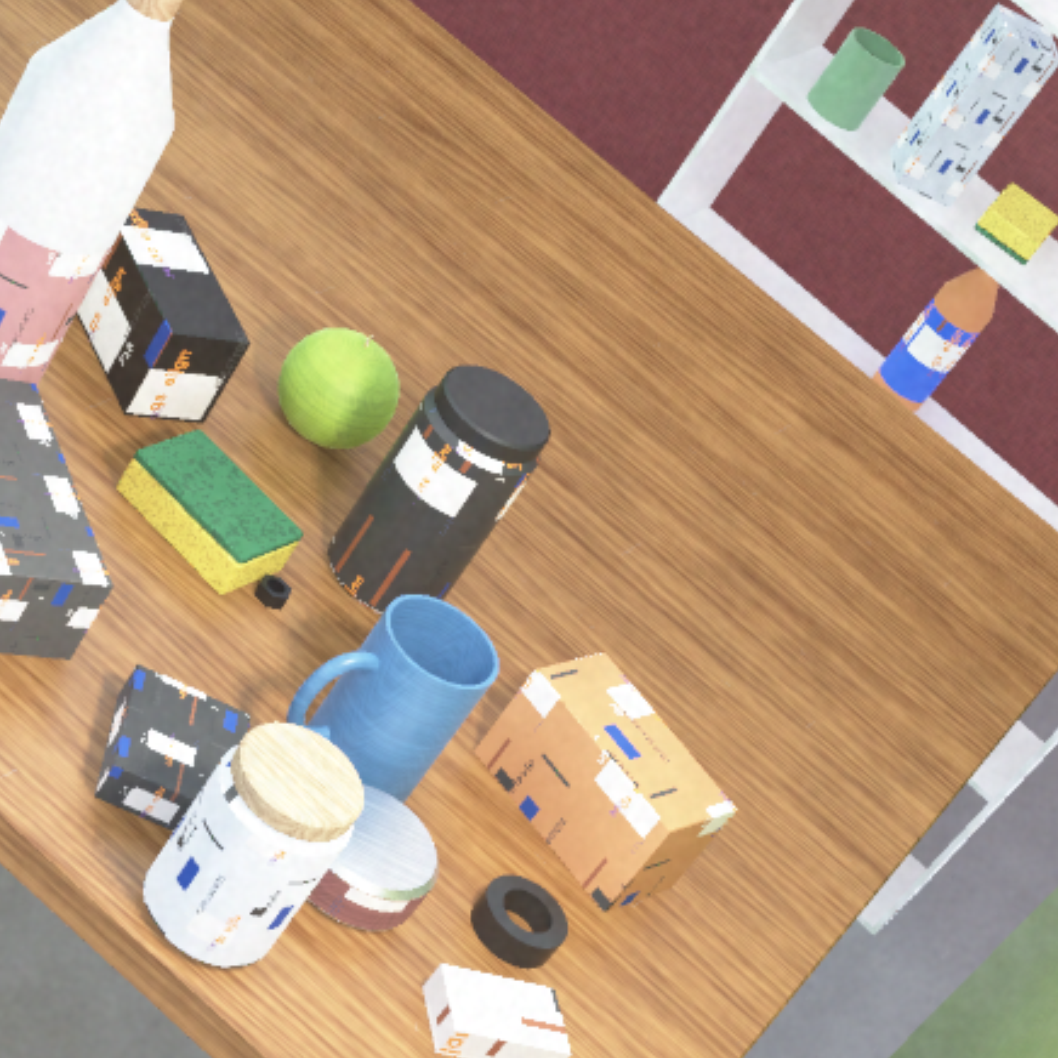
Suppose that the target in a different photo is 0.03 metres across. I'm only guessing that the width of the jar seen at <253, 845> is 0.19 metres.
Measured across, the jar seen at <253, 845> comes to 0.07 metres.
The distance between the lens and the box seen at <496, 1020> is 1.49 metres.
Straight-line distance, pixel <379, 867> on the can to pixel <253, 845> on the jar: 0.14 metres.
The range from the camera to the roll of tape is 1.56 metres.
